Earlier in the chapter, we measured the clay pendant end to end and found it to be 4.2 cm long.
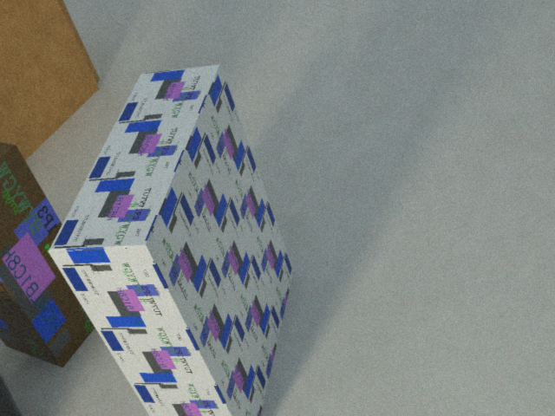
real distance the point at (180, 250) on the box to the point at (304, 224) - 27.1 cm.
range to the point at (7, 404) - 62 cm.
